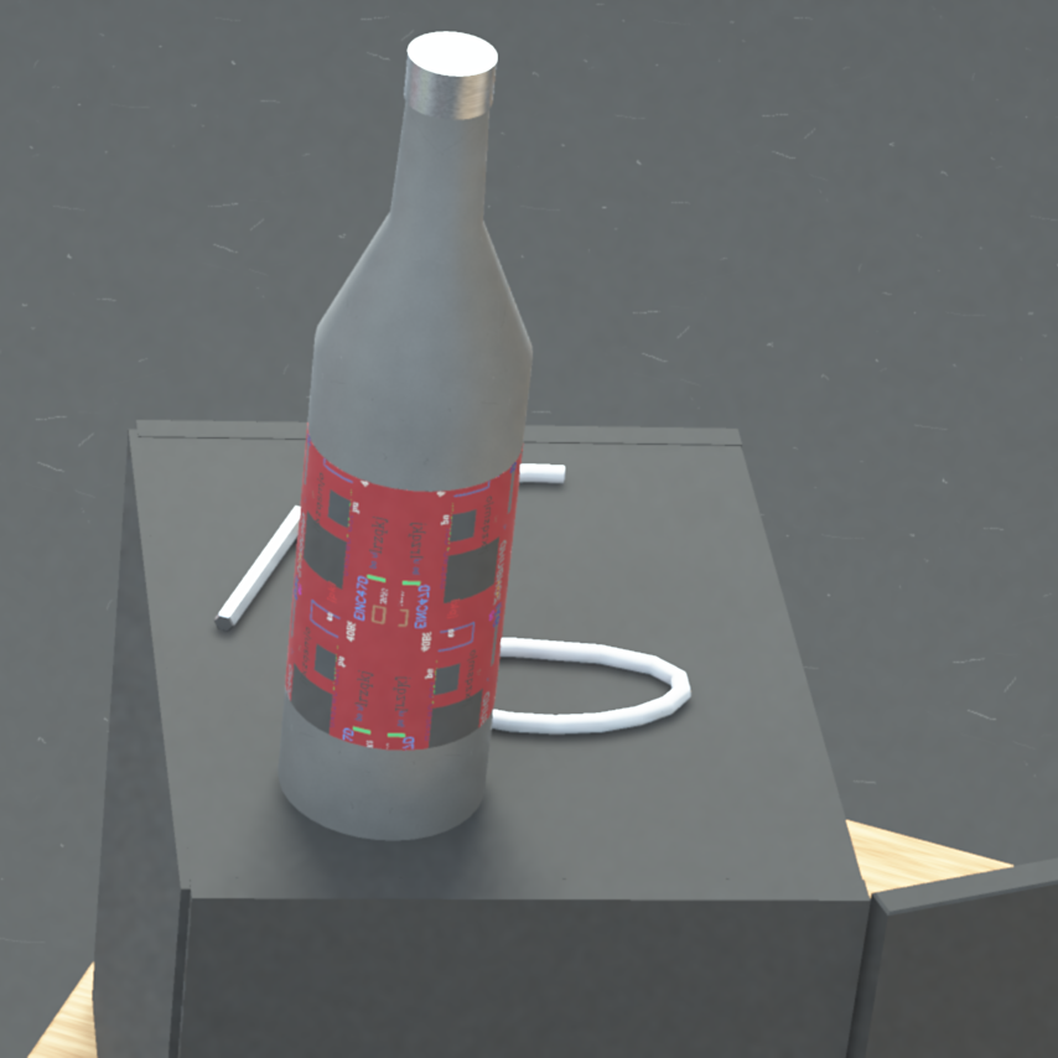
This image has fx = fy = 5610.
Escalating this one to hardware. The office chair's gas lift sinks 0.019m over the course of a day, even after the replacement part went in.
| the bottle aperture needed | 0.07m |
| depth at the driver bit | 2.14m |
